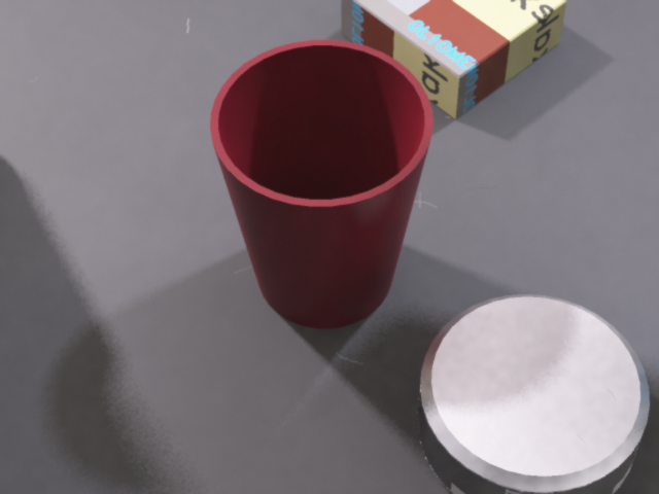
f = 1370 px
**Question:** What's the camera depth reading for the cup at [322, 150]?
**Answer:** 565 mm

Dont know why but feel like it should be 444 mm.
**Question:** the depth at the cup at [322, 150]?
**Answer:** 565 mm

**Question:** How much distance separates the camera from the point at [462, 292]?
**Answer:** 574 mm

